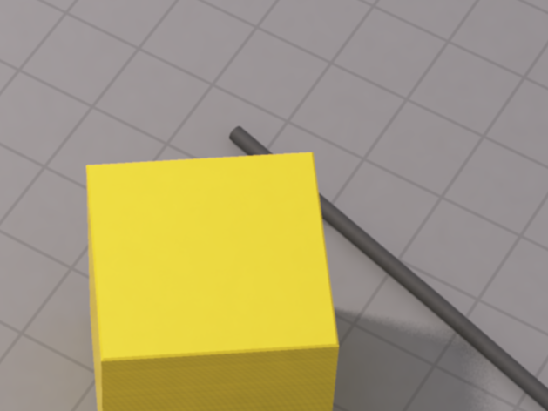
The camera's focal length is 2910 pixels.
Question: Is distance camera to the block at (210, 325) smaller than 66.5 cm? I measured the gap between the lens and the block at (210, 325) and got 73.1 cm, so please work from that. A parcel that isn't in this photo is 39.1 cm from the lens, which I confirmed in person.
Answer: No

